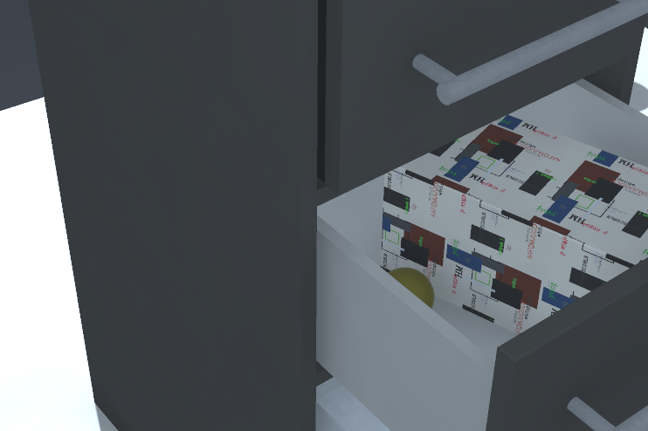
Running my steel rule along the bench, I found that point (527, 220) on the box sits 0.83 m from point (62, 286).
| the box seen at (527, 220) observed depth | 0.913 m. |
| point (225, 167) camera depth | 0.903 m. |
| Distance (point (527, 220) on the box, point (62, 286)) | 0.83 m. |
